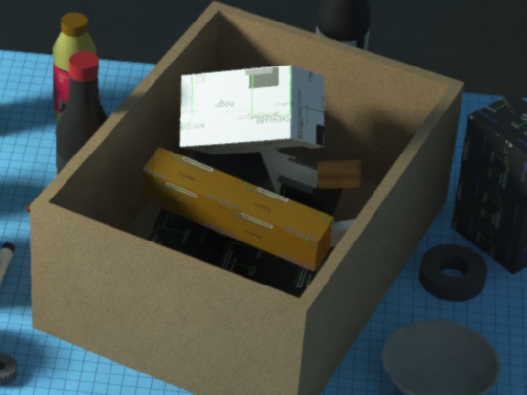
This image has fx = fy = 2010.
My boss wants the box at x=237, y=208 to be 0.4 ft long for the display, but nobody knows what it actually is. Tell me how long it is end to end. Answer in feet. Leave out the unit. 0.7
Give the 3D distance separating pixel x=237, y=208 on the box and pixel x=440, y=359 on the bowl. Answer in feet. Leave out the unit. 0.9
